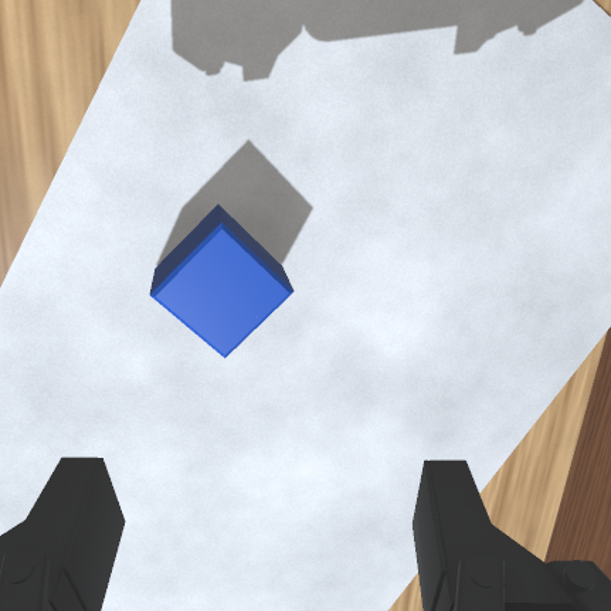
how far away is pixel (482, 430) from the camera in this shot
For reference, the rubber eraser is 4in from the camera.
11.4in
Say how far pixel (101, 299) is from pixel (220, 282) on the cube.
2.3in
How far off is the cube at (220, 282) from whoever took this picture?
8.2in
